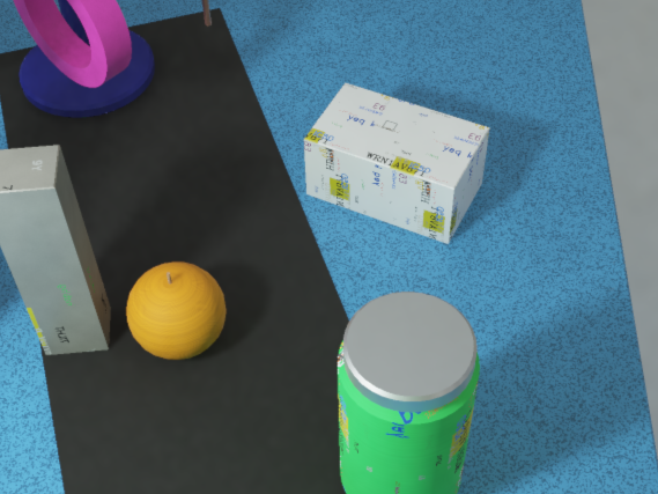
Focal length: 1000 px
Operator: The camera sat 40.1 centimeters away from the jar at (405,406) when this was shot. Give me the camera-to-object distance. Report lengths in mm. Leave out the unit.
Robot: 401
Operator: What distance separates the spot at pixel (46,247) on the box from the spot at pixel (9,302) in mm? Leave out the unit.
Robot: 109
